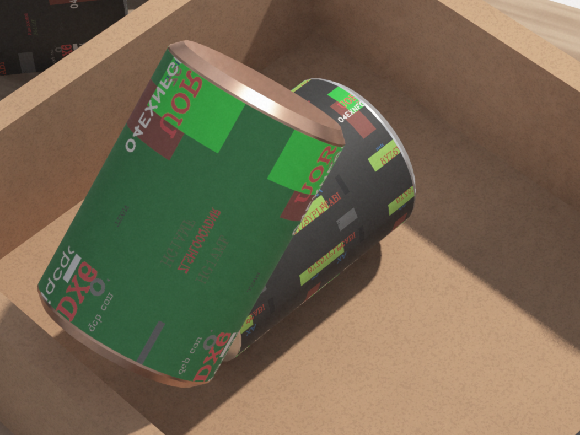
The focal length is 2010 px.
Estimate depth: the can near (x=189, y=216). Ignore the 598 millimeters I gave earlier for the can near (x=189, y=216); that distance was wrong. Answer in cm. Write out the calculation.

Physical span ≈ 7.3 cm
Endpoints: (100, 170), (275, 266)
Span in pixels = √((275 - 100)² + (266 - 170)²) = 200 px
Distance from the camera = focal length × physical span / span in pixels = 2010 × 7.3 / 200 = 73.4 cm
